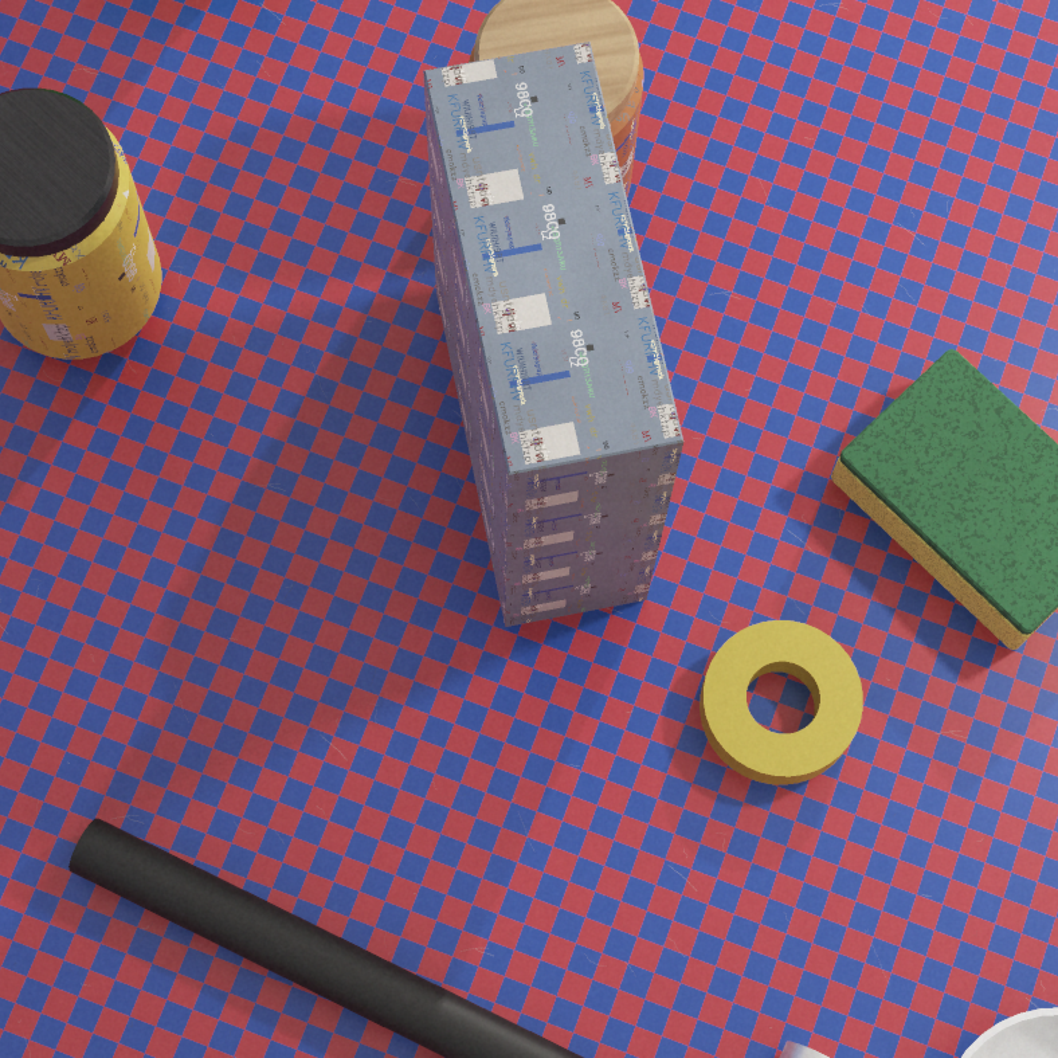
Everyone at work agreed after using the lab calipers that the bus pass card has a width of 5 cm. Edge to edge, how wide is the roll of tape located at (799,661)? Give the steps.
Distance from the camera ≈ 100.9 cm
Opposite edges: (714, 658), (846, 746)
Apparent size = √((846 - 714)² + (746 - 658)²) = 159 px
Focal length ≈ 2350 px
Actual size = distance from the camera × apparent size / focal length = 100.9 × 159 / 2350 = 6.8 cm
